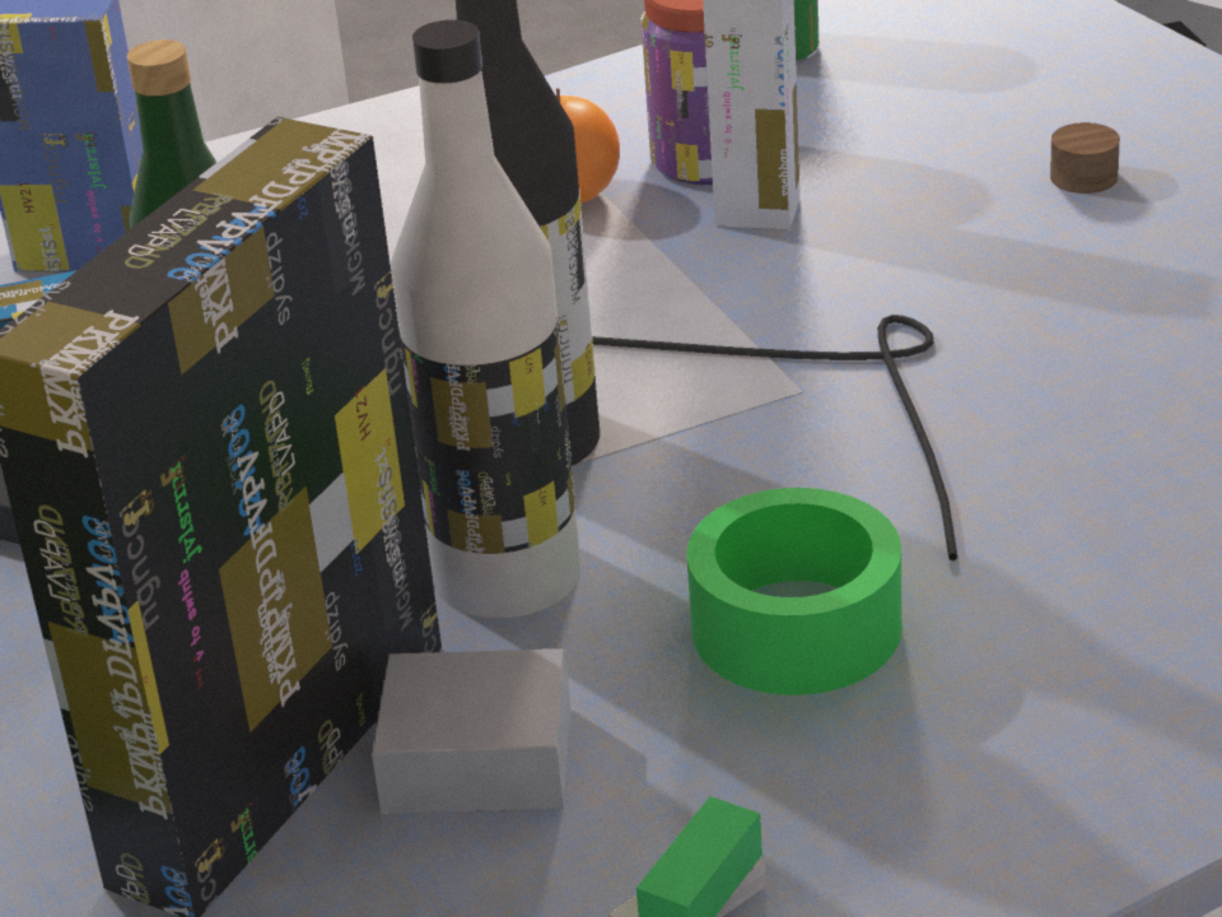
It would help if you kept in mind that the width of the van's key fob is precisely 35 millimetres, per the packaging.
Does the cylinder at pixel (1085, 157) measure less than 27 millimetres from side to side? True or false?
false

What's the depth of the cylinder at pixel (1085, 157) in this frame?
Depth: 1611 millimetres.

